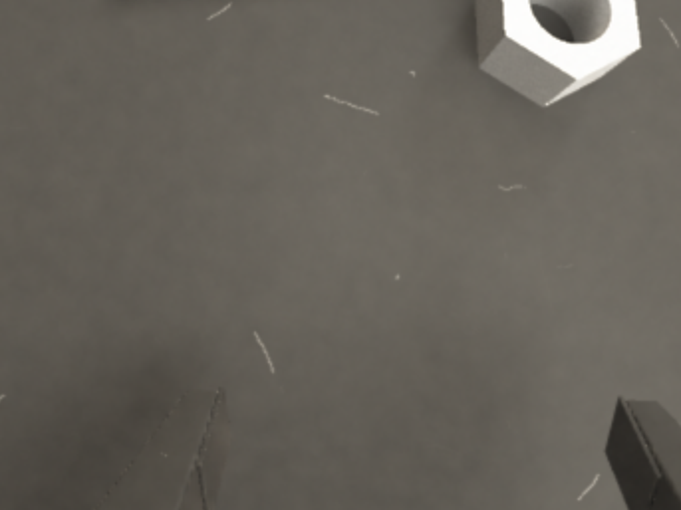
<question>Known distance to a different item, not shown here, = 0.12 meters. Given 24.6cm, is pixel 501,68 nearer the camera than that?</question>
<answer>yes</answer>
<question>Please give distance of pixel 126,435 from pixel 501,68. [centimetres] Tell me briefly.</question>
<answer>That's roughly 13.4cm.</answer>
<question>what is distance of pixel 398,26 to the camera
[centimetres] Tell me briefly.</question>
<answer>17.2cm or so.</answer>
